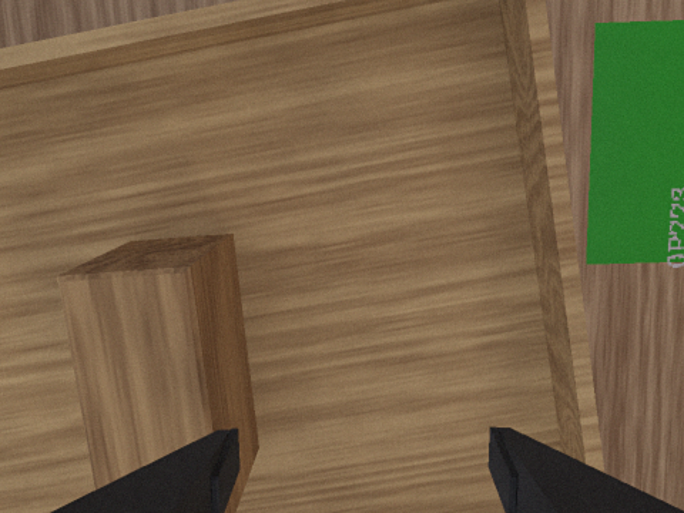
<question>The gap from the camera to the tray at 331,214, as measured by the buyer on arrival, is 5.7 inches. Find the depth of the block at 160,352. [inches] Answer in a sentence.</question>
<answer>The distance from the camera to the block at 160,352 is 4.5 inches.</answer>
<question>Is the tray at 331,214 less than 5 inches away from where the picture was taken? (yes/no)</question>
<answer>no</answer>
